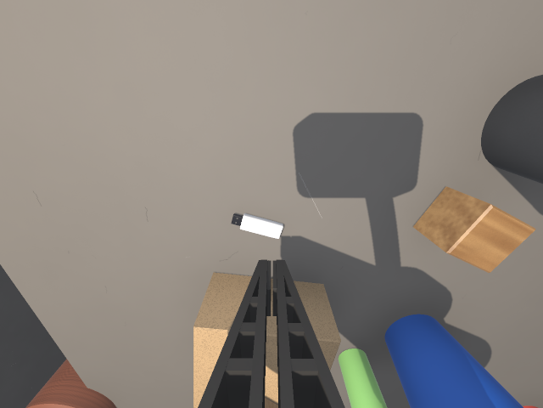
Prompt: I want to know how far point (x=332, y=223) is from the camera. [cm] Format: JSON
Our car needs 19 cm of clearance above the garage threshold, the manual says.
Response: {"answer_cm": 16}

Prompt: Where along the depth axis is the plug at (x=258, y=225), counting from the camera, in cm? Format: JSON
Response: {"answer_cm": 15}

